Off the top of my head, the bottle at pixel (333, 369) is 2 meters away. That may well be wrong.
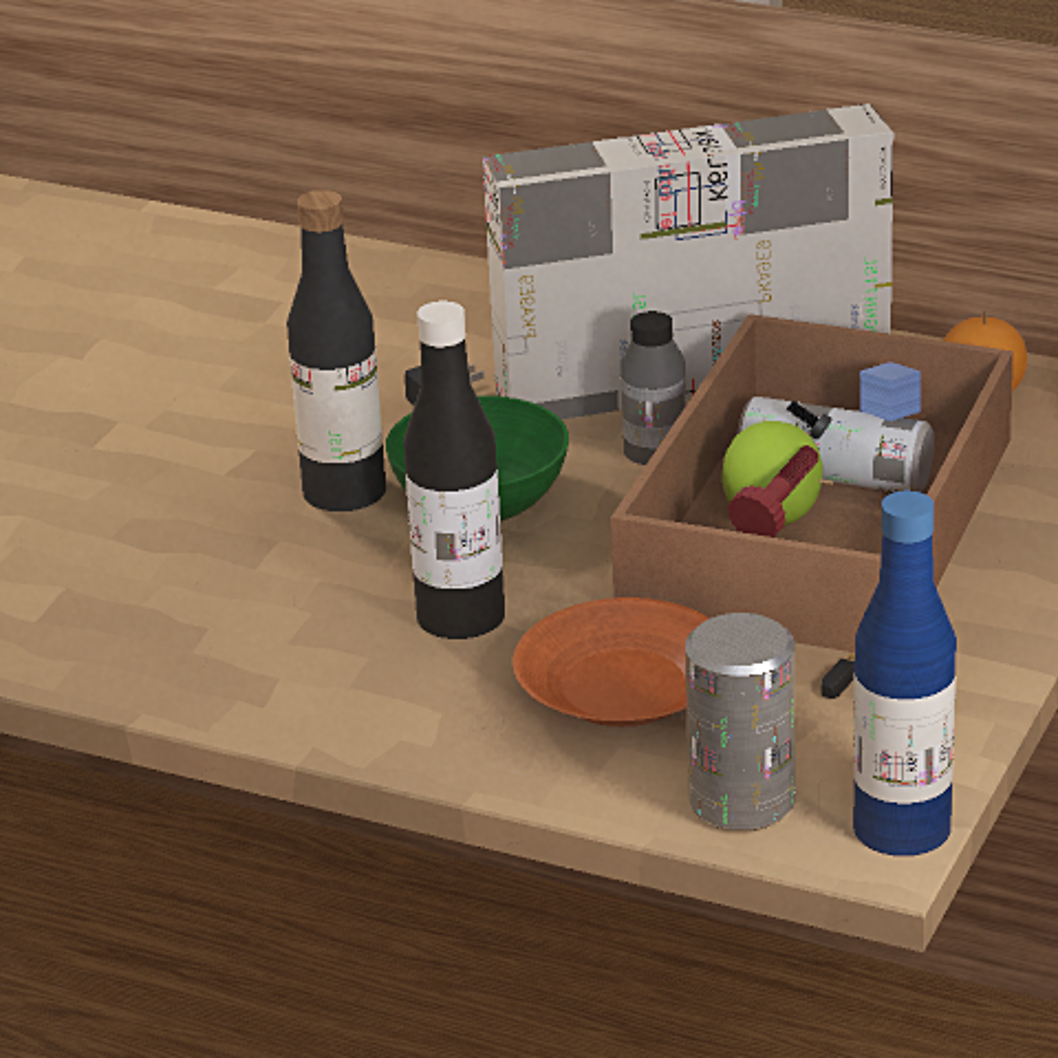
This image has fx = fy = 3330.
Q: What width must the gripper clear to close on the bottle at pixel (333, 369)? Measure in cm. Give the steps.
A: Depth: about 231.2 cm
Edge pixels: (289, 354), (372, 347)
Apparent size = sqrt((372 - 289)^2 + (354 - 347)^2) = 83 px
Physical size = depth * apparent size / focal length = 231.2 * 83 / 3330 = 5.8 cm
